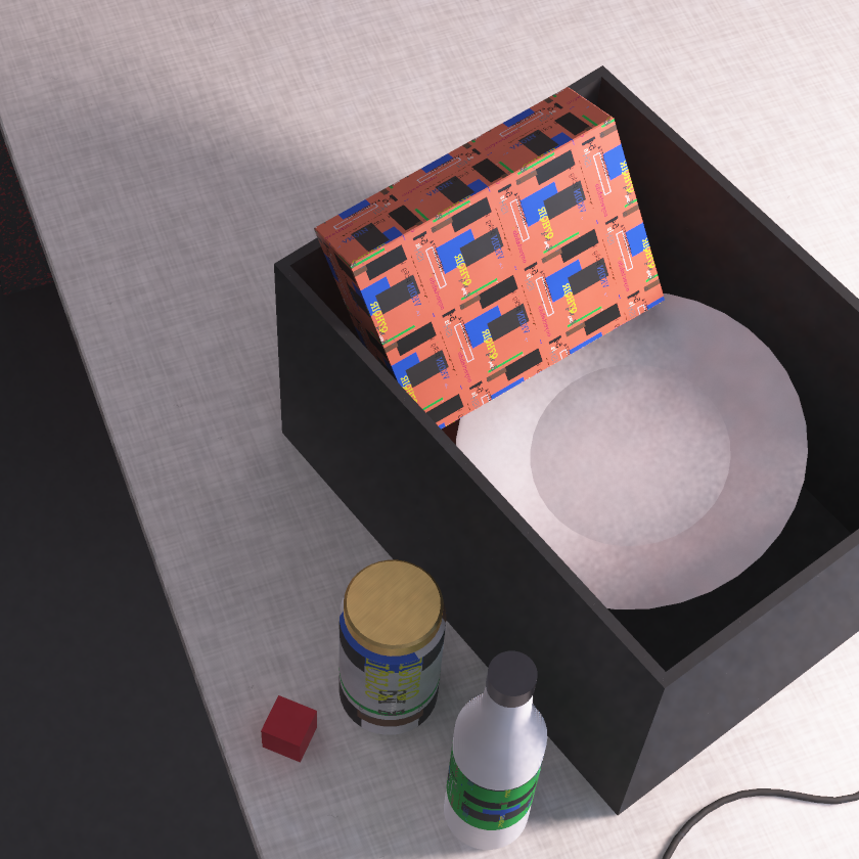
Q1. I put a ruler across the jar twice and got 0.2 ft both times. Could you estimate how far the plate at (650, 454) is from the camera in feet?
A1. 3.9 ft

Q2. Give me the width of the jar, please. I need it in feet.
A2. 0.2 ft

